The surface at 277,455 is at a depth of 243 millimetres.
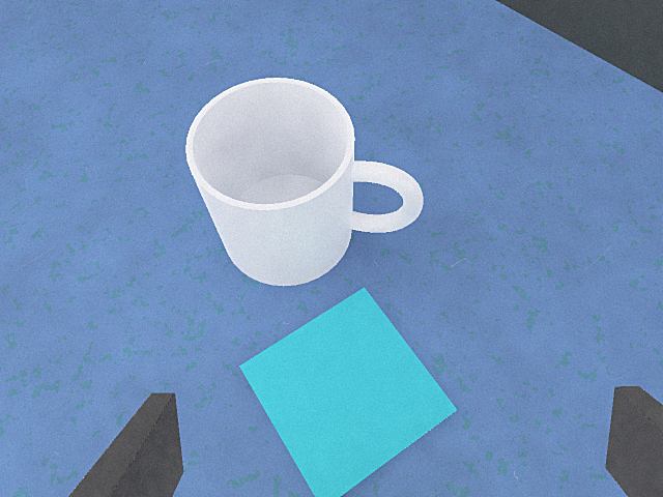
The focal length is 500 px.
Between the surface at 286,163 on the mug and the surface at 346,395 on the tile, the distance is 142 millimetres.
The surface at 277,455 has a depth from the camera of 243 millimetres.
